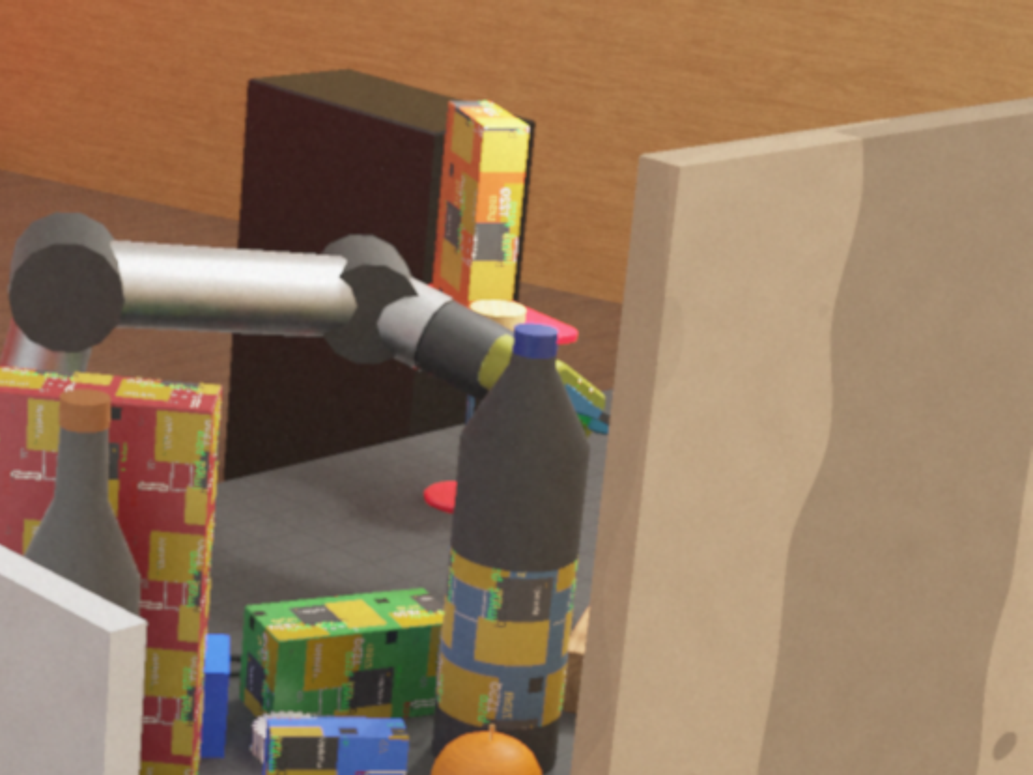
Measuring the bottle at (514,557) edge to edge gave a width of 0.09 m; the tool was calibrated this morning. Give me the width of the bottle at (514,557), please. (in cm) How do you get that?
Physical size ≈ 9.0 cm (from the question)
Answer: 9.0 cm
